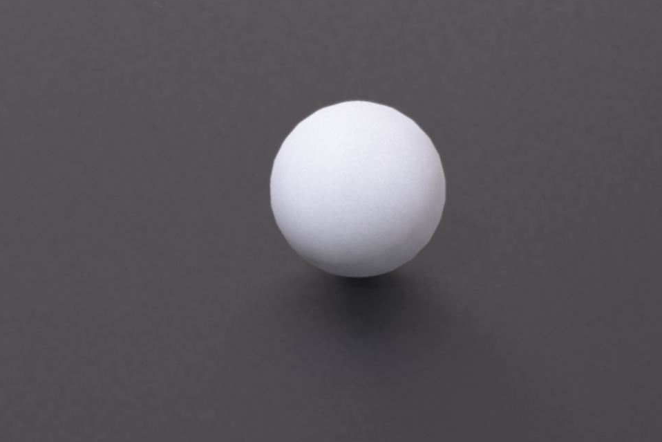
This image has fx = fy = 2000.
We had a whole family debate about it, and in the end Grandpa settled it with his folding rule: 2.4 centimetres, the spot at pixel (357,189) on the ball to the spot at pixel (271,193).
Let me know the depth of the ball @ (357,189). 42 centimetres.
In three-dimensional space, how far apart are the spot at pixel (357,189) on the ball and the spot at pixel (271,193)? 2.4 centimetres.
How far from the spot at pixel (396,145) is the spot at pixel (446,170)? 8.2 centimetres.
